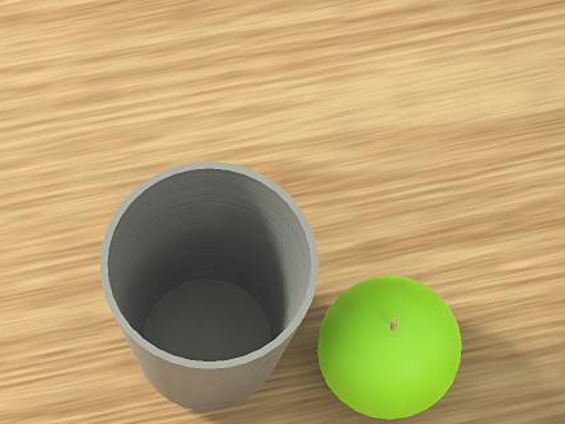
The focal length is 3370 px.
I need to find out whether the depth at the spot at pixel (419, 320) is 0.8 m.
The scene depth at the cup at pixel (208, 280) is 1.5 m.
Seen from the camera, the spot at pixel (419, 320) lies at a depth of 1.4 m.
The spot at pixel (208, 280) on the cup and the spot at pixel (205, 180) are 0.1 m apart.
